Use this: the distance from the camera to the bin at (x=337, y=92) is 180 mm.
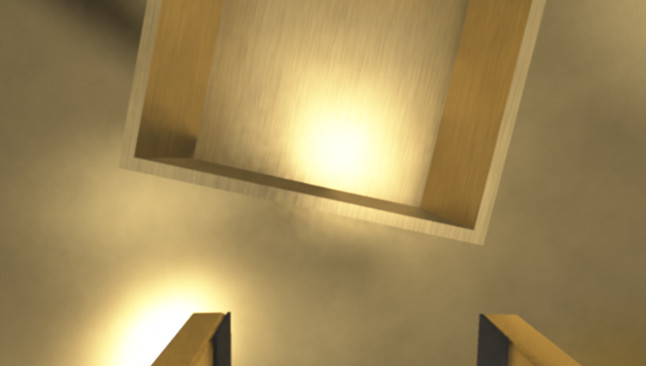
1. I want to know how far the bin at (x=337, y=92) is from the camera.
The stated value is 180 mm.
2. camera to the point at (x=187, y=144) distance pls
The camera is 166 mm from the point at (x=187, y=144).
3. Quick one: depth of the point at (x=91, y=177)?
179 mm from the camera.
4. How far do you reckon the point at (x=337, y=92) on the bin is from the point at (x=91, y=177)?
I get 145 mm.
